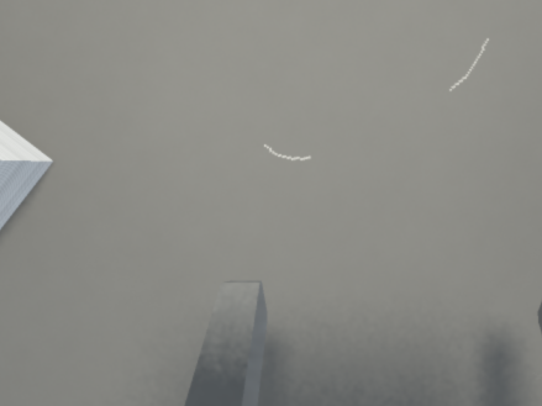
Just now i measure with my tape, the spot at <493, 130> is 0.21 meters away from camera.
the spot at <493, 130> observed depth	0.21 meters
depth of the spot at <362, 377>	0.221 meters
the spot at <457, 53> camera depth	0.209 meters
